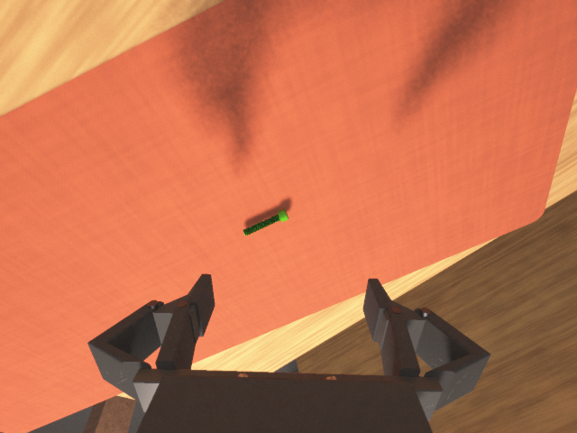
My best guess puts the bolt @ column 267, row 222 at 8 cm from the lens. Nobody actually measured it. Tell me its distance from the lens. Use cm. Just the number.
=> 20.3
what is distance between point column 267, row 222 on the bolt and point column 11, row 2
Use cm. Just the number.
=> 17.2
